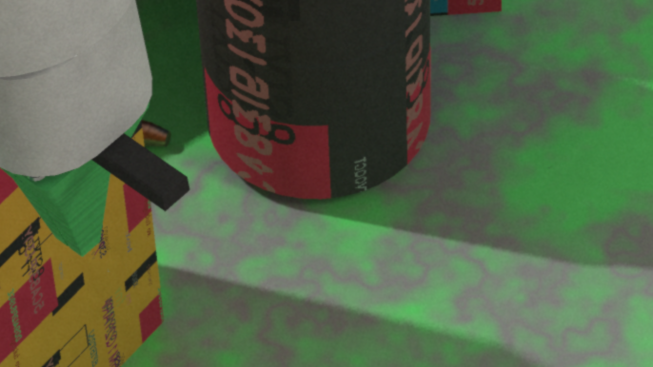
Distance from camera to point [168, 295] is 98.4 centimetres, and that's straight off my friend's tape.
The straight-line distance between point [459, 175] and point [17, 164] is 32.2 centimetres.
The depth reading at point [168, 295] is 98.4 centimetres.
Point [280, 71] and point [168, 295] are 8.5 centimetres apart.
